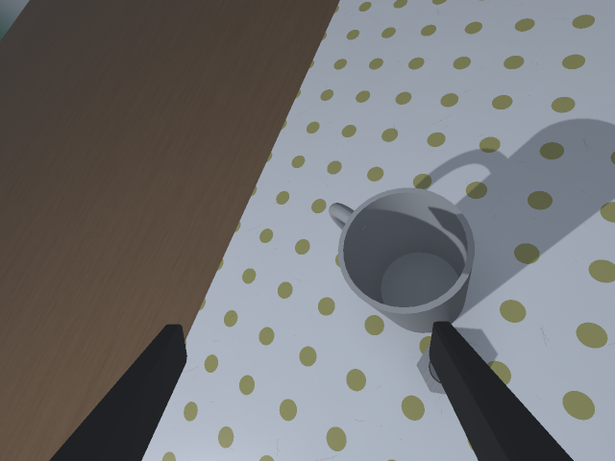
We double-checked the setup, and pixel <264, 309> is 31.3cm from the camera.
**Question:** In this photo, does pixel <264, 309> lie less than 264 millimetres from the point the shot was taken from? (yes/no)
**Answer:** no

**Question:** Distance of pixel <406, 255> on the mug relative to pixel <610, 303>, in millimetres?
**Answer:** 134 millimetres

